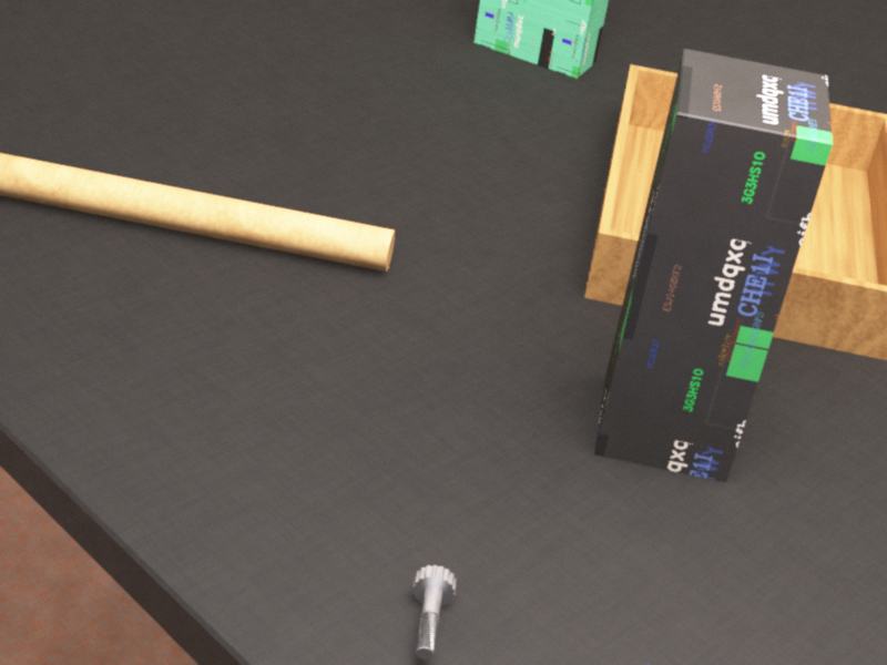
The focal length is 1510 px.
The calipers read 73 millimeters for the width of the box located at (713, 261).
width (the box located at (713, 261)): 73 millimeters.
